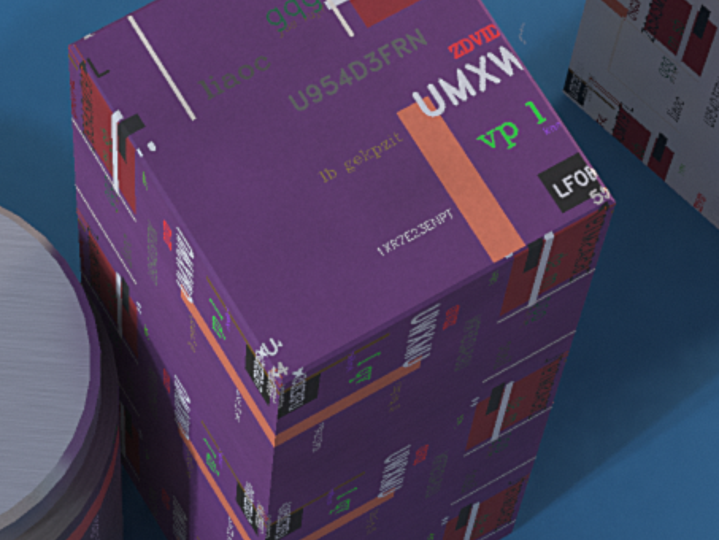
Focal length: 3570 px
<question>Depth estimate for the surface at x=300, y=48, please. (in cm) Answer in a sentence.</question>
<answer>It's about 63.5 centimeters away.</answer>
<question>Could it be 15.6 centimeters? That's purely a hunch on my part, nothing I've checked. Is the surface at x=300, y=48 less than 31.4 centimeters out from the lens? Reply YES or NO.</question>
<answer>NO.</answer>
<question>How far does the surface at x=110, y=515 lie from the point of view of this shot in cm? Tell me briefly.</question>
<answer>Depth: 74.5 centimeters.</answer>
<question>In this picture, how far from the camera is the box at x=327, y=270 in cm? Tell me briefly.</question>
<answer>Close to 62 centimeters.</answer>
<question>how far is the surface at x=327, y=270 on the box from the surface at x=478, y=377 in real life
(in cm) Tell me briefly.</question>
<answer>About 6.8 centimeters, straight-line.</answer>
